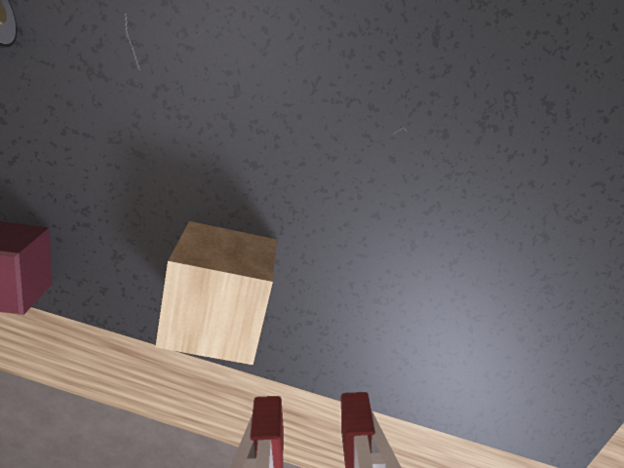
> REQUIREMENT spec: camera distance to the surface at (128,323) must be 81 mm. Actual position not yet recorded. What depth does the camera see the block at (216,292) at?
That's 209 mm.
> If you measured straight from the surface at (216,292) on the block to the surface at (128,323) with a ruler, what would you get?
About 82 mm apart.
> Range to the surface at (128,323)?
264 mm from the camera.
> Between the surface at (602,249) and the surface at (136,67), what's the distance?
237 mm
